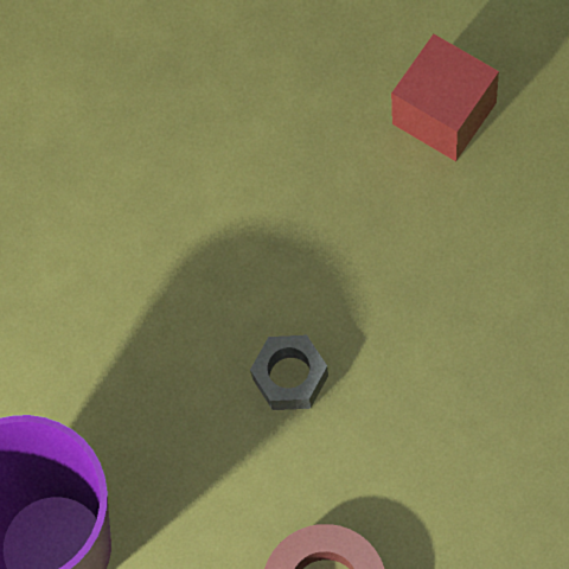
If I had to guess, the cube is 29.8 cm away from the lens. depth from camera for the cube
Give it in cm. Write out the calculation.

Physical span ≈ 4.8 cm
Opposite edges: (405, 73), (484, 120)
Span in the image = √((484 − 405)² + (120 − 73)²) = 92 px
Focal length ≈ 2140 px
Depth = focal length × physical span / span in the image = 2140 × 4.8 / 92 = 111.7 cm
